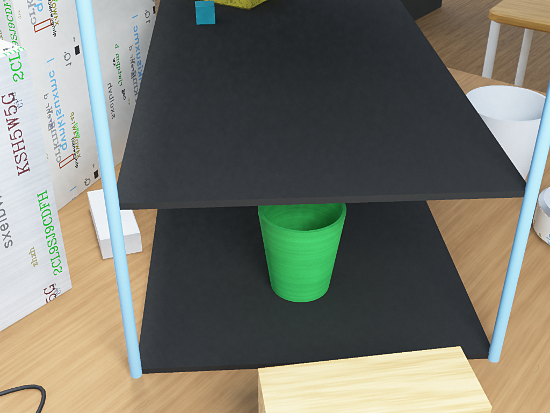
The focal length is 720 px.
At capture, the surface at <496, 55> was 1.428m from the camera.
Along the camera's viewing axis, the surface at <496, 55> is 1.428m out.
